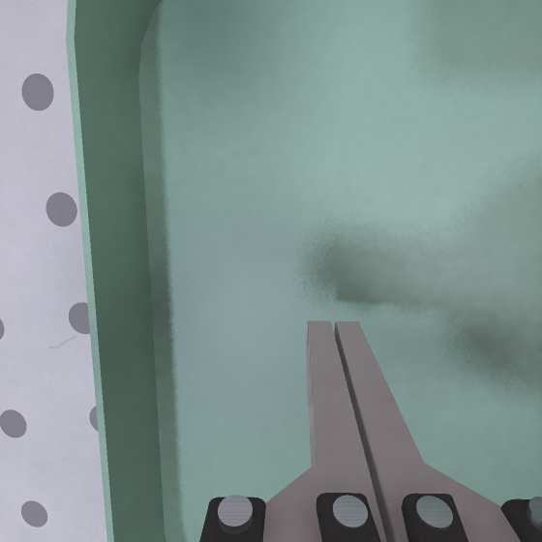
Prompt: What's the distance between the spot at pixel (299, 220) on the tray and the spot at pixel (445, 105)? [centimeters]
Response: Straight-line distance, the spot at pixel (299, 220) on the tray to the spot at pixel (445, 105): 5.4 centimeters.

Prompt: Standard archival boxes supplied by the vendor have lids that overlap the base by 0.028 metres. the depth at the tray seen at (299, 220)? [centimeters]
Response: The range from the camera to the tray seen at (299, 220) is 13.3 centimeters.

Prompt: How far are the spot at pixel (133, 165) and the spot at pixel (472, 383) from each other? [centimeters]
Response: Going straight from the spot at pixel (133, 165) to the spot at pixel (472, 383) covers 12.8 centimeters.

